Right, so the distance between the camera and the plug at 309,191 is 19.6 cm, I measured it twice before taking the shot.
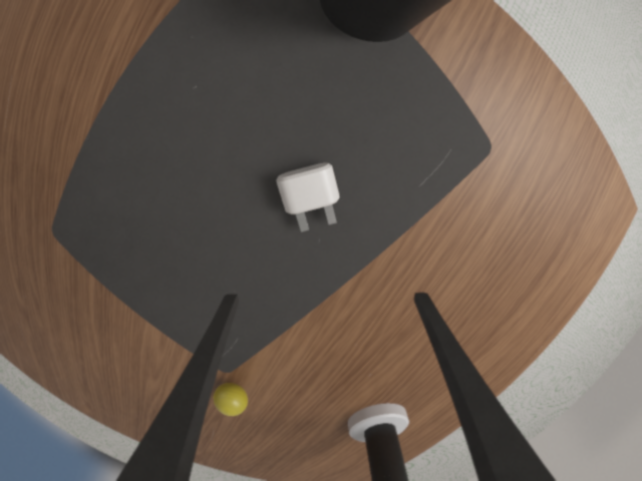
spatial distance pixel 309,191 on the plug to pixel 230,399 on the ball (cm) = 25
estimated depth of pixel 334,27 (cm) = 16.6
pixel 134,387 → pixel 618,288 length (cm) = 301.4
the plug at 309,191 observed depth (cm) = 19.6
